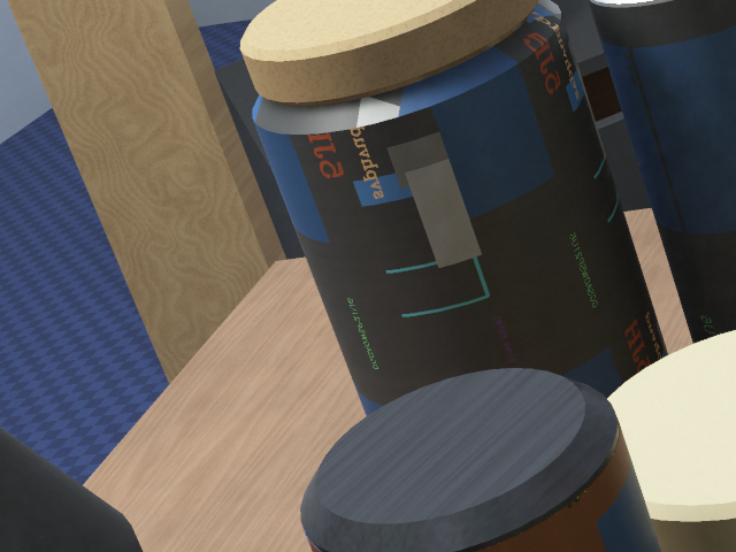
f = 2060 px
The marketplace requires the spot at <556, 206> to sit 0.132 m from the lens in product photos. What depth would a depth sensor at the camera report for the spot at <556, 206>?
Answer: 0.505 m
